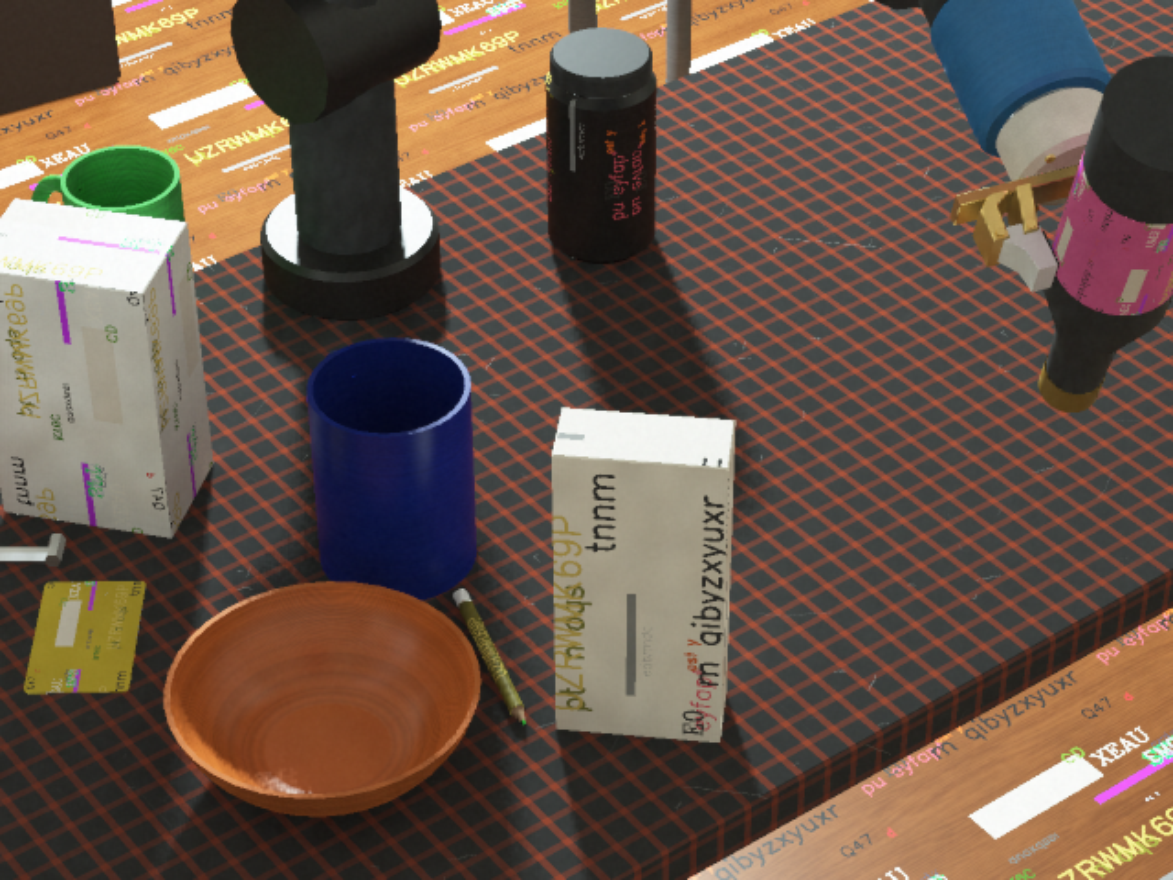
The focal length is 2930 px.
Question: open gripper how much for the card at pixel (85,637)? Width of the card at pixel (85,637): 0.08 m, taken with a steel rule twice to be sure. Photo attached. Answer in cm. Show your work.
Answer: Physical span: about 8.0 cm, as given
Answer: 8.0 cm
